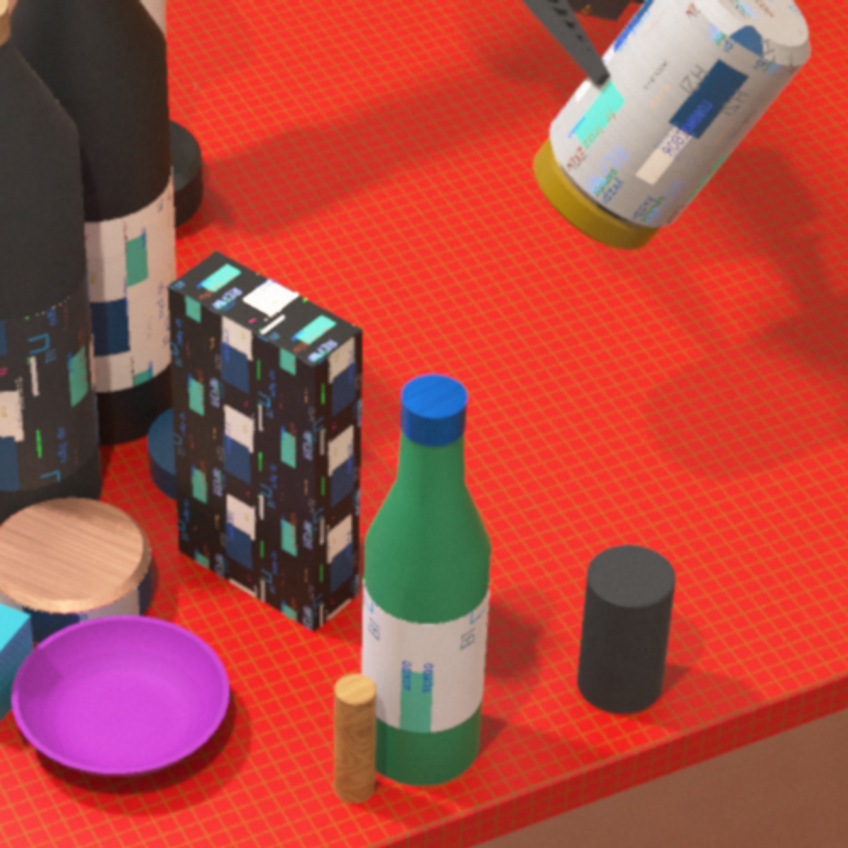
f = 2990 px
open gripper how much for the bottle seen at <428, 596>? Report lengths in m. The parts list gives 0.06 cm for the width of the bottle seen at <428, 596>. That 0.06 cm doesn't fit this picture. I'd estimate 0.06 meters.
